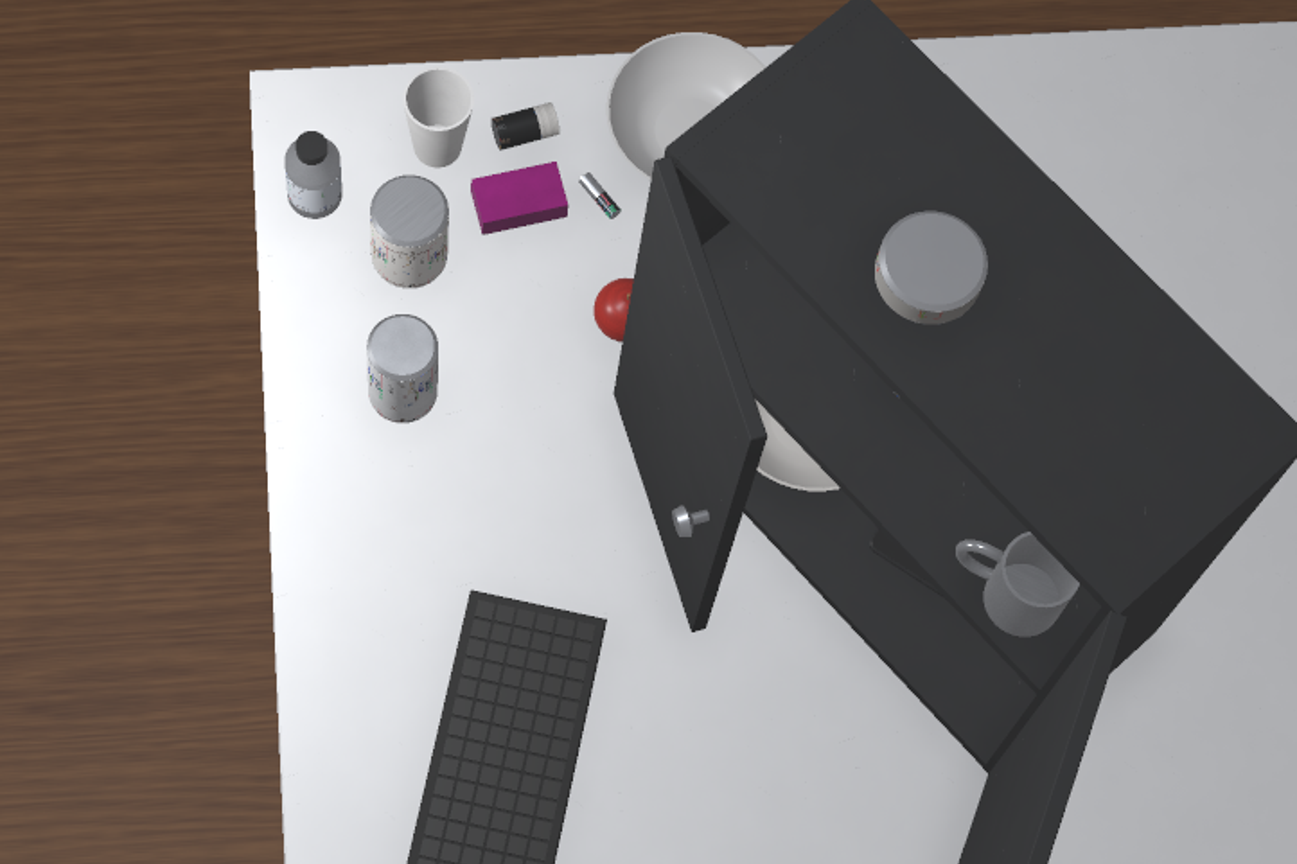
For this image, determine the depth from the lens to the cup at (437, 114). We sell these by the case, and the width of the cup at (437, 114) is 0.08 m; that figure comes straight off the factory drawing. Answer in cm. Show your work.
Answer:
Real size ≈ 8.0 cm, as given
Opposite edges: (406, 116), (469, 116)
Apparent size = 469 - 406 = 63 px
Focal length ≈ 3090 px
Depth = focal length · real size / apparent size = 3090 · 8.0 / 63 = 392.4 cm
